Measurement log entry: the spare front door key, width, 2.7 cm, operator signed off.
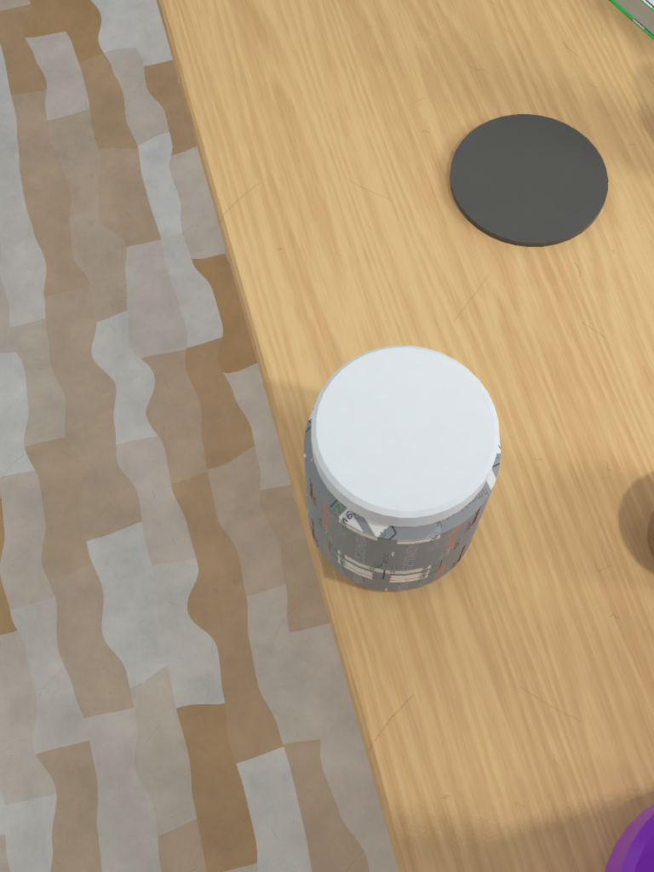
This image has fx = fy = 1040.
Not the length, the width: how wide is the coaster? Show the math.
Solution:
Depth ~ 57.4 cm
Edge pixels: (450, 180), (607, 180)
Apparent span = 607 - 450 = 157 px
Actual span = depth * apparent span / focal length = 57.4 * 157 / 1040 = 8.7 cm
